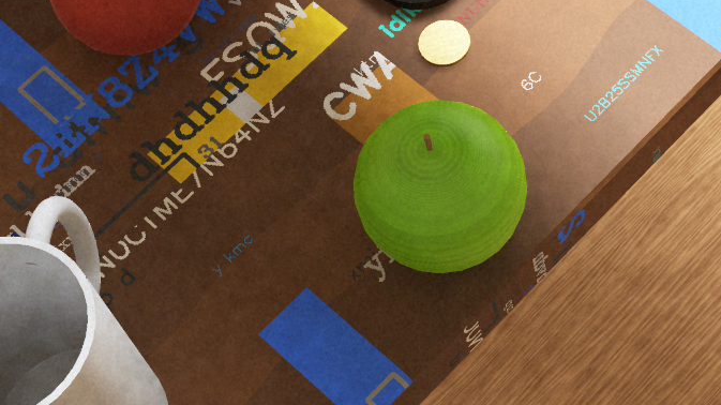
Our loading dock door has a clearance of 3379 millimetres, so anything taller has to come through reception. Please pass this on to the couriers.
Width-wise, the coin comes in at 24 millimetres.
